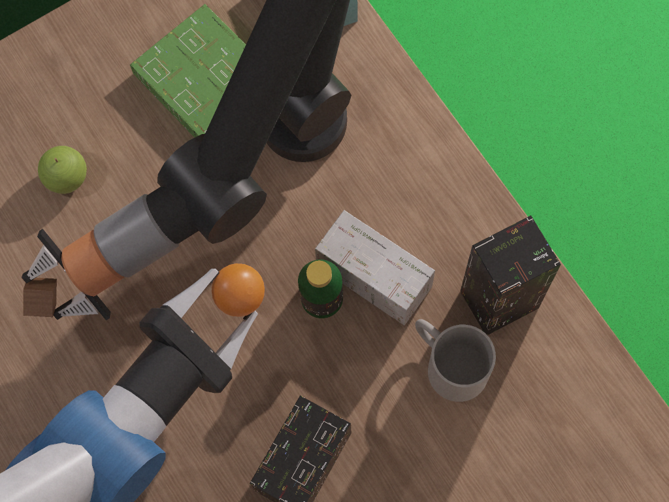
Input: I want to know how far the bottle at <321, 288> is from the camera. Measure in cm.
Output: 153 centimetres
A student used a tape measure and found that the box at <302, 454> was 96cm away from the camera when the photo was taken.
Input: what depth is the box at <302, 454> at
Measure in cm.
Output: 96 centimetres
